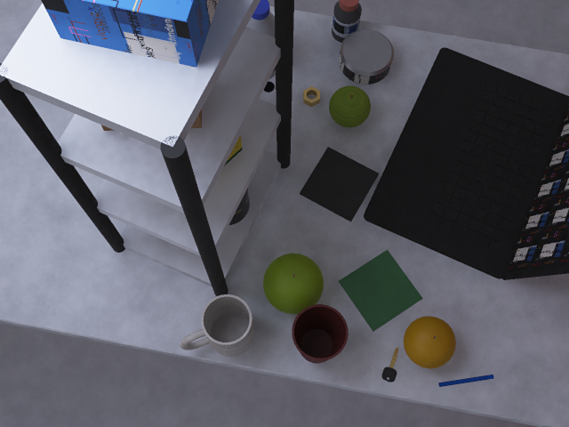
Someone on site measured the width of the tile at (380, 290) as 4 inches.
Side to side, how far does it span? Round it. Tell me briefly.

The width of the tile at (380, 290) is 4 inches.

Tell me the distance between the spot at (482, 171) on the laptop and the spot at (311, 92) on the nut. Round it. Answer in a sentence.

Going straight from the spot at (482, 171) on the laptop to the spot at (311, 92) on the nut covers 14 inches.

